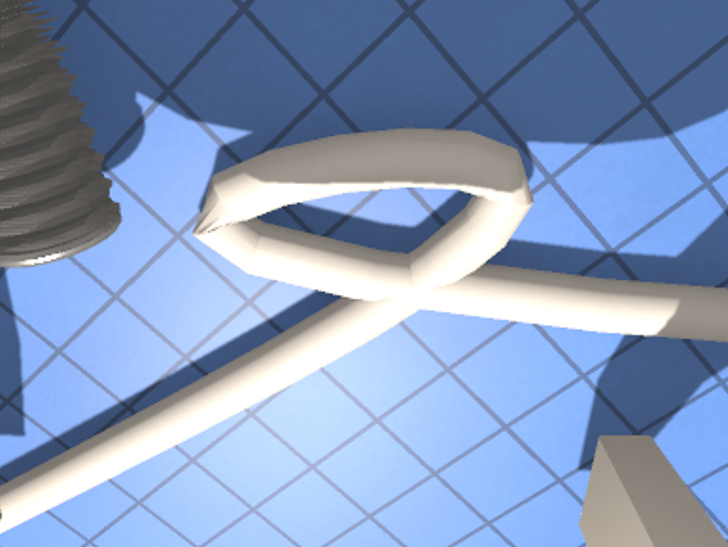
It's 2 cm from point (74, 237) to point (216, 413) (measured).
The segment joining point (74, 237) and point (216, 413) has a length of 2 cm.
